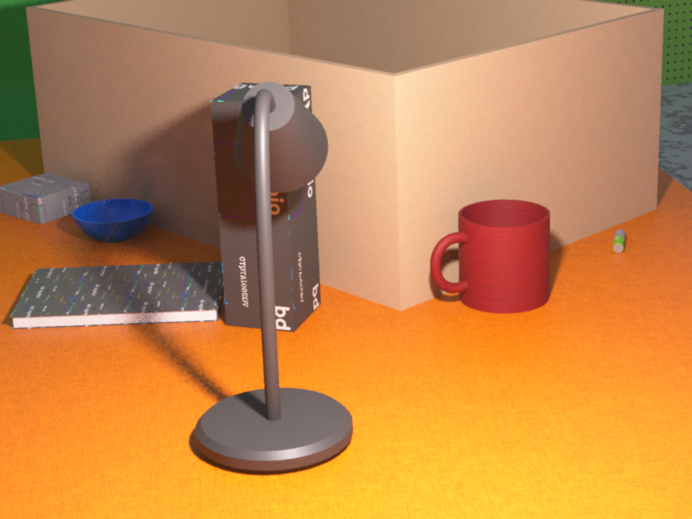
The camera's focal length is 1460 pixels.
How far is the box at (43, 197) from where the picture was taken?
162.6 centimeters.
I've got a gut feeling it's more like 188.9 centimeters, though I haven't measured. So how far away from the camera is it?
162.6 centimeters.
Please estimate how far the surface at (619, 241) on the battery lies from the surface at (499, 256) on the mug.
21.4 centimeters.
